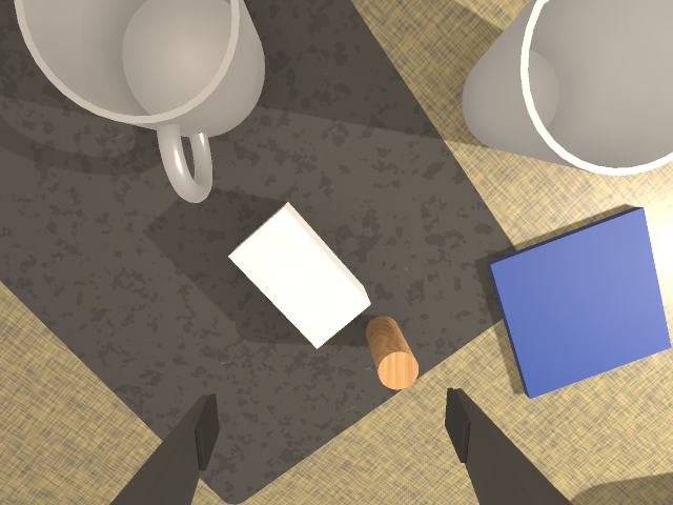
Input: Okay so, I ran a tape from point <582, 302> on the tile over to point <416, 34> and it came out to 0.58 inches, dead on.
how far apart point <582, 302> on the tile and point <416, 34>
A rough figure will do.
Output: It looks closer to 8 inches, so I'd double-check that 0.58 inches.
